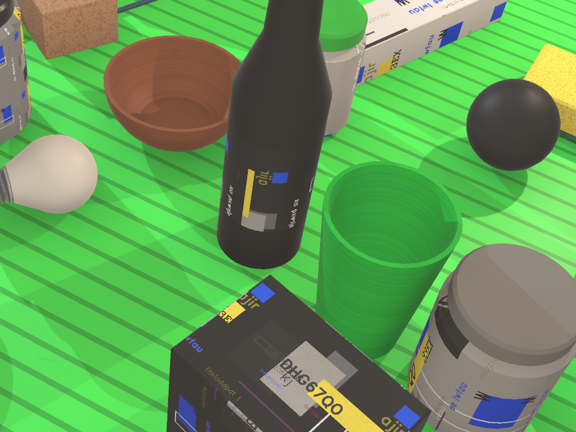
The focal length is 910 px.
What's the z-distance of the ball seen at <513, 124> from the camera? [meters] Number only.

0.671

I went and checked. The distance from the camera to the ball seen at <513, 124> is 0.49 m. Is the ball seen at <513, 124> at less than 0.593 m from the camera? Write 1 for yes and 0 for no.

1

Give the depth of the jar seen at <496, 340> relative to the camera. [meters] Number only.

0.352

